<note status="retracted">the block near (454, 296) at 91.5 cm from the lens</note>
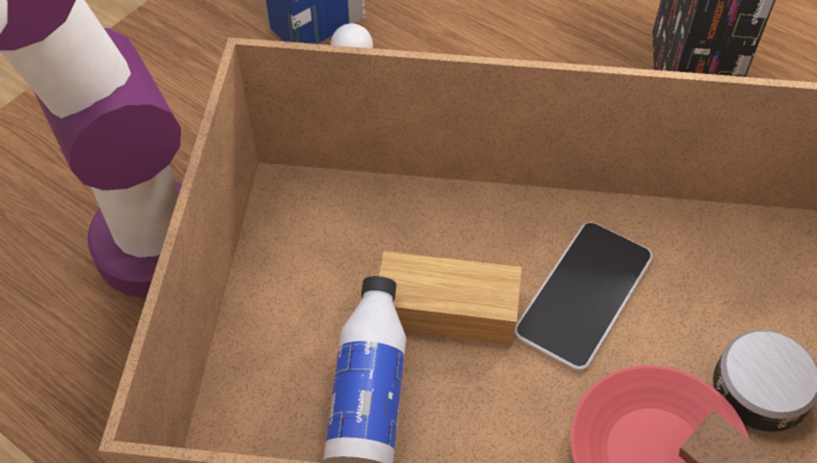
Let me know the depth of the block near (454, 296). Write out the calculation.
True span ≈ 10.9 cm
Endpoints: (396, 292), (518, 306)
Apparent span = √((518 - 396)² + (306 - 292)²) = 123 px
Focal length ≈ 980 px
Distance = focal length × true span / apparent span = 980 × 10.9 / 123 = 86.8 cm
